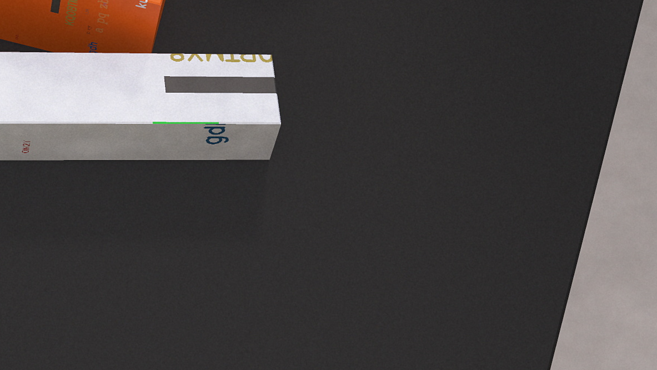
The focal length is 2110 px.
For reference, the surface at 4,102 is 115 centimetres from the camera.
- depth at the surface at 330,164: 122 centimetres
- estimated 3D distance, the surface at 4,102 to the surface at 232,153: 13 centimetres
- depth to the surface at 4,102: 115 centimetres
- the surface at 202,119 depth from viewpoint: 117 centimetres
